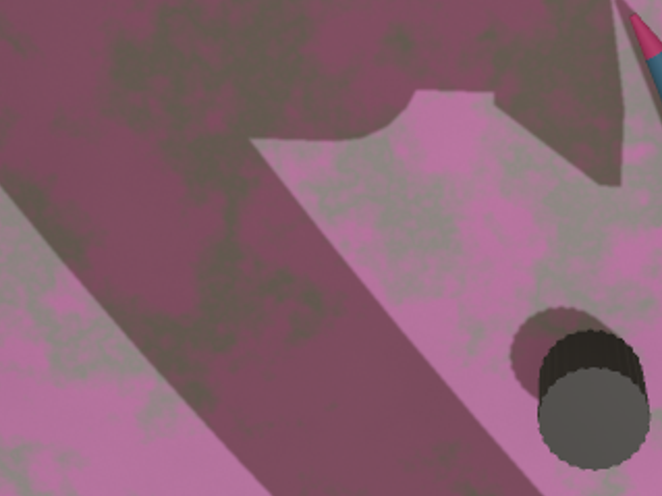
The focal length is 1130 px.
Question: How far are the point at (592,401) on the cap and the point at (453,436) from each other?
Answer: 4.3 centimetres.

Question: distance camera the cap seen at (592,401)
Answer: 23.4 centimetres.

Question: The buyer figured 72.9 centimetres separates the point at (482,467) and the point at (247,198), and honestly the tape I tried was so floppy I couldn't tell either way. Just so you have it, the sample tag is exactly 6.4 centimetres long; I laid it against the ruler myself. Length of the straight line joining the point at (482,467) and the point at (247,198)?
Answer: 8.3 centimetres.

